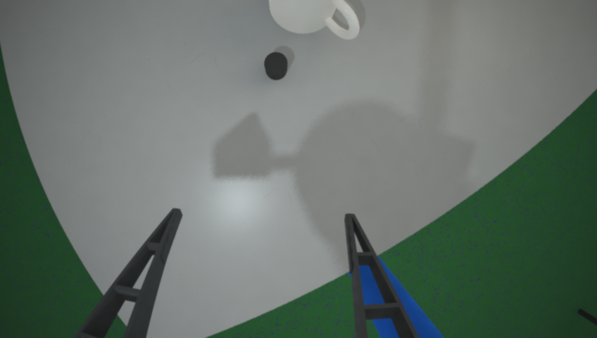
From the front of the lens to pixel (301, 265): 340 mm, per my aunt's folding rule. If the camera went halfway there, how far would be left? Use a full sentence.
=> Going by the figure you gave, it's 170 mm.
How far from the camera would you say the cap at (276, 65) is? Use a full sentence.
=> The cap at (276, 65) is at a depth of 283 mm.
